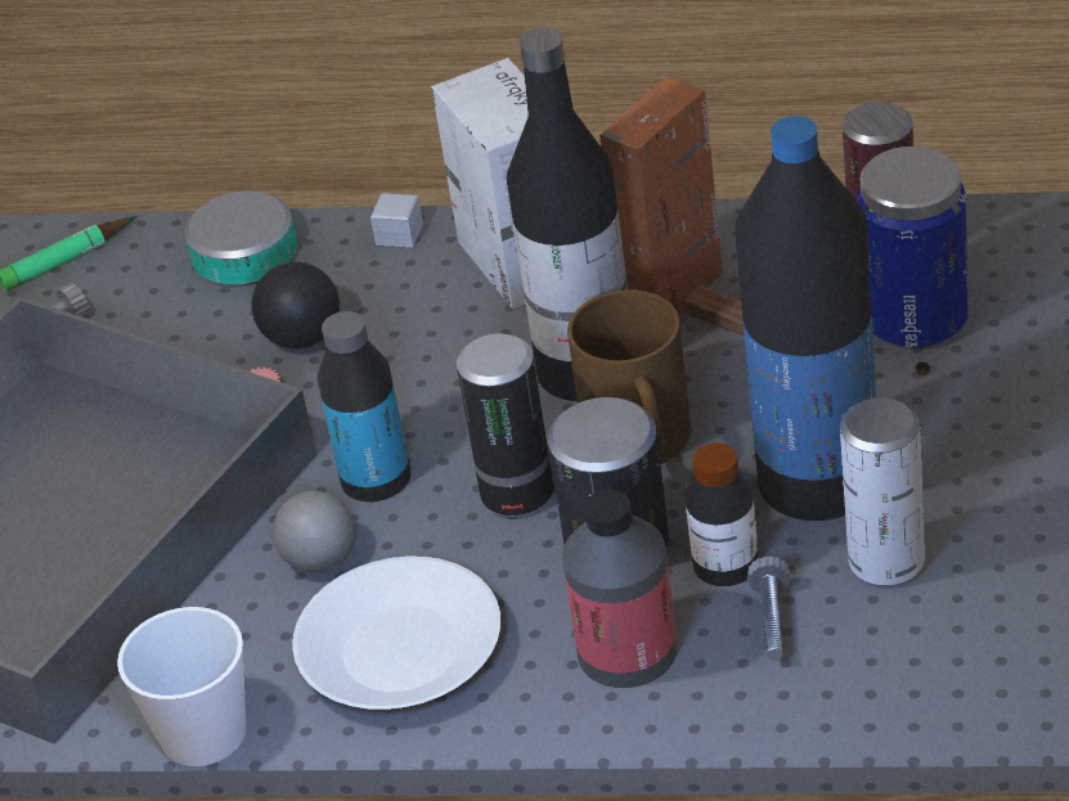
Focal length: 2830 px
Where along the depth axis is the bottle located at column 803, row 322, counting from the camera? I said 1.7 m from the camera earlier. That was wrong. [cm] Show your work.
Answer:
Real size ≈ 8.5 cm
Opposite edges: (744, 322), (871, 314)
Apparent size = √((871 − 744)² + (322 − 314)²) = 127 px
Depth = focal length × real size / apparent size = 2830 × 8.5 / 127 = 189.4 cm
